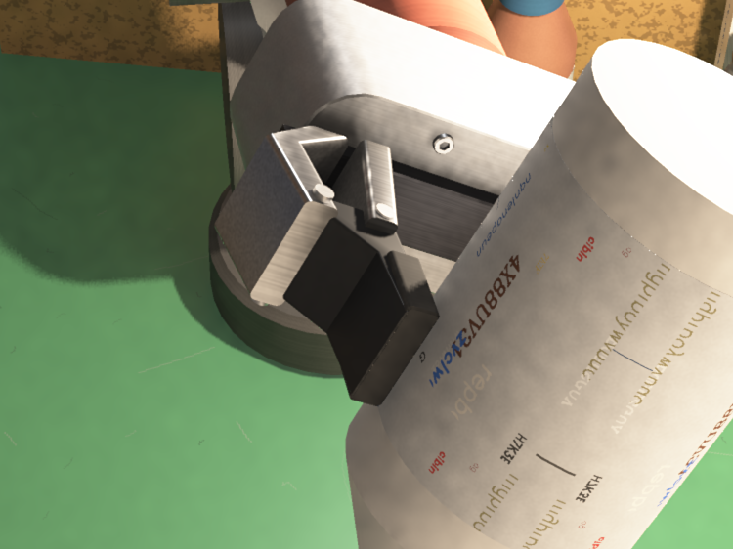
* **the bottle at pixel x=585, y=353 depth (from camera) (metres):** 0.413
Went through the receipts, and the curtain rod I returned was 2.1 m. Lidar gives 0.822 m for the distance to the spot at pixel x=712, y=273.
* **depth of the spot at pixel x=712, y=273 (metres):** 0.822
